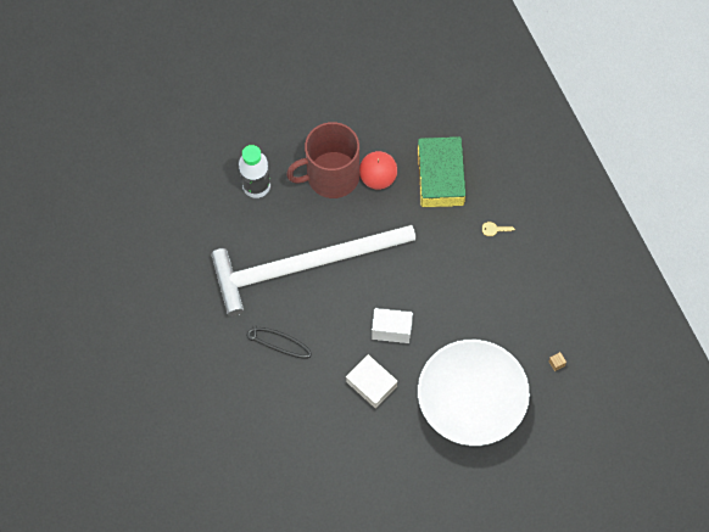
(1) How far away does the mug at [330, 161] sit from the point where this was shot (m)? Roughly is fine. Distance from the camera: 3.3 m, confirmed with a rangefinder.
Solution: 3.3
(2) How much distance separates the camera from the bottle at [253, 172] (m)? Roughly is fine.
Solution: 3.2
